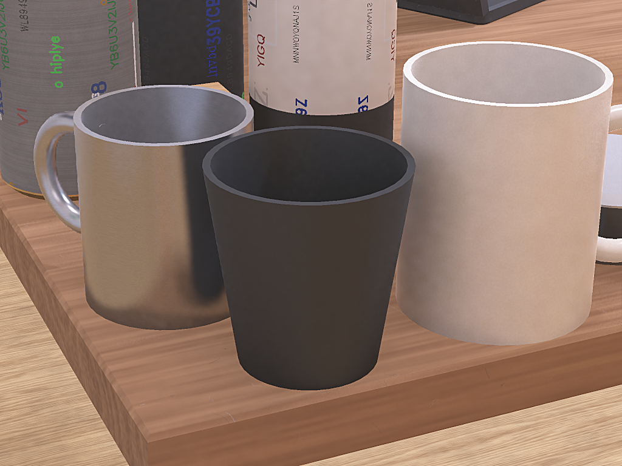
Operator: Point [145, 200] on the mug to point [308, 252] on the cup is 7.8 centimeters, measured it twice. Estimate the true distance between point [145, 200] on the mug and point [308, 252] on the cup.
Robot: 7.8 centimeters
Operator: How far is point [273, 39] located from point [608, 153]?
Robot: About 15.6 centimeters
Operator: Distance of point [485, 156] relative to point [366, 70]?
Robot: About 15.7 centimeters
